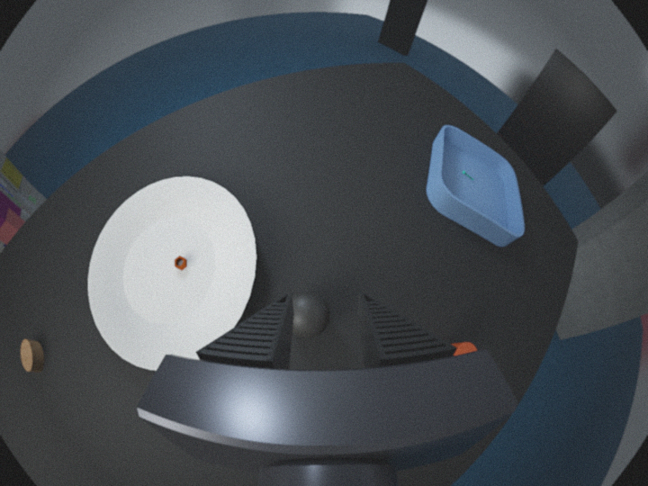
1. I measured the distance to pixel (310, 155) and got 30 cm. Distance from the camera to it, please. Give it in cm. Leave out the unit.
30
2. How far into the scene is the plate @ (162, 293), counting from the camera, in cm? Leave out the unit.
19.7
